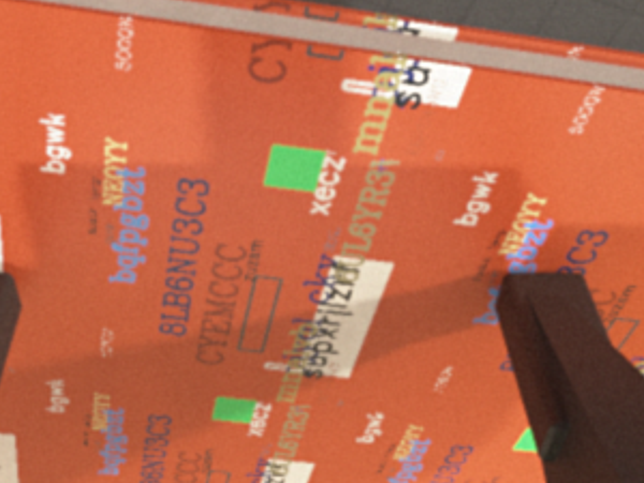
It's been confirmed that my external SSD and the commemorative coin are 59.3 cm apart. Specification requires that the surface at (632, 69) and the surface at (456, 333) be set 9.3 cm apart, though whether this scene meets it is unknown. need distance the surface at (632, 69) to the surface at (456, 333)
~4.3 cm
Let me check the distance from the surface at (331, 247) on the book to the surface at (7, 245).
~4.2 cm
